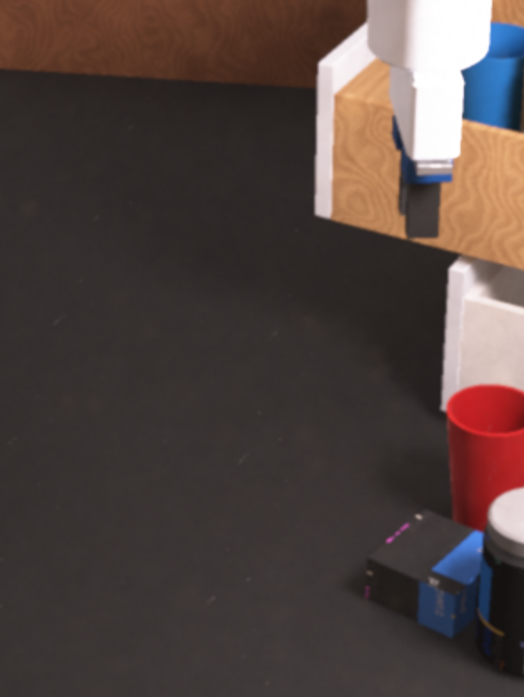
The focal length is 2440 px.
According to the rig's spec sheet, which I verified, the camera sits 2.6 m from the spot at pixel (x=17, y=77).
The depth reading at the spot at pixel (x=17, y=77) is 2.6 m.
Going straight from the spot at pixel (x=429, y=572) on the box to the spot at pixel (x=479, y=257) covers 0.3 m.
